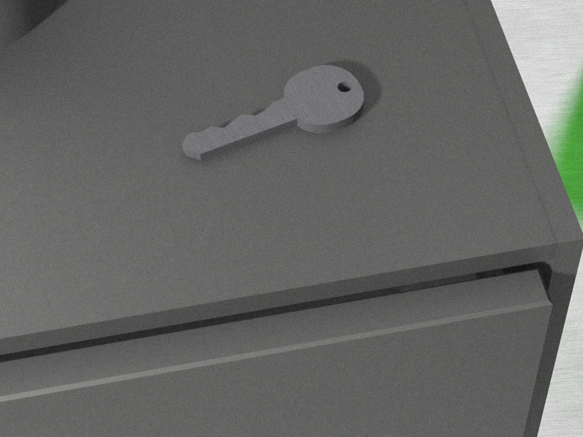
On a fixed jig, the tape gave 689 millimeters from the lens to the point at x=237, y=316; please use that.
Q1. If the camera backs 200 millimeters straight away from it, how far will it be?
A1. 889 millimeters

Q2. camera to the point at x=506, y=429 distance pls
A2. 536 millimeters

